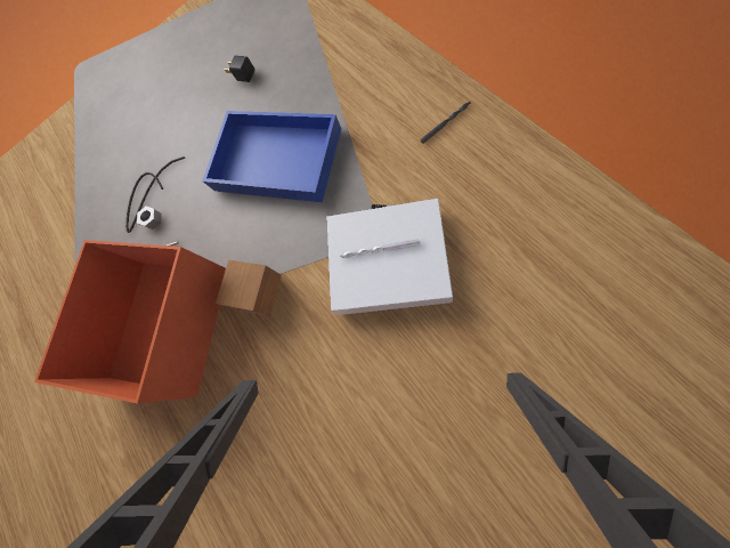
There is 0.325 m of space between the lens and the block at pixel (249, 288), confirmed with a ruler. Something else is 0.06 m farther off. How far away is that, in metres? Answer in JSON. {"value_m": 0.385}
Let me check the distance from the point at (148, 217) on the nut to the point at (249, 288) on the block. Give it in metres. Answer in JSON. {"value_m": 0.196}
